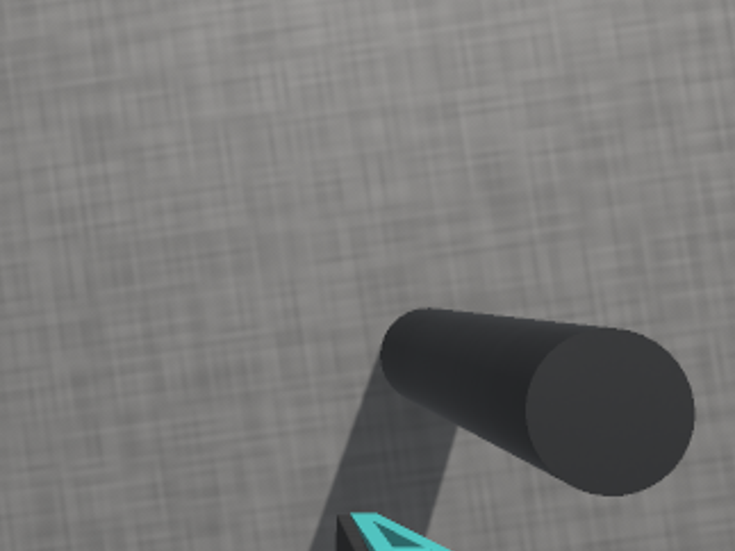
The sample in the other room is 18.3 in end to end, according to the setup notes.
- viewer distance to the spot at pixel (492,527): 8.4 in
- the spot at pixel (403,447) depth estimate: 8.2 in
